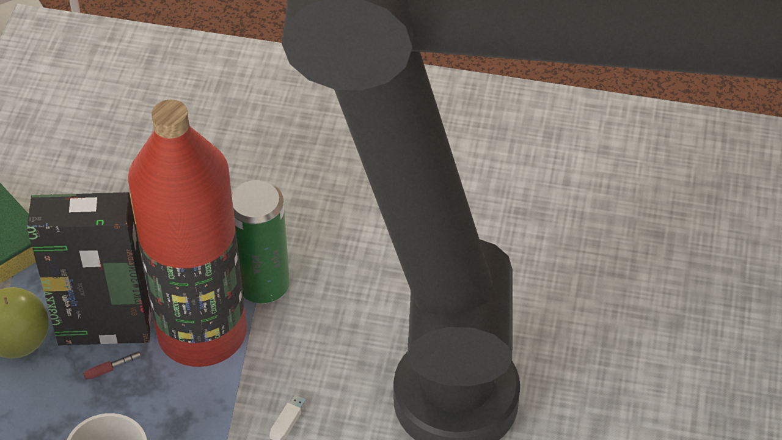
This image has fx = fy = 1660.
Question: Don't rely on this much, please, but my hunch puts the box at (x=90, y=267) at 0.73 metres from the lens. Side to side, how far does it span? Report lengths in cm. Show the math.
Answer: Distance from the camera ≈ 153.1 cm
Edge pixels: (40, 278), (141, 259)
Apparent size = sqrt((141 - 40)^2 + (278 - 259)^2) = 103 px
True size = distance from the camera * apparent size / focal length = 153.1 * 103 / 1660 = 9.5 cm
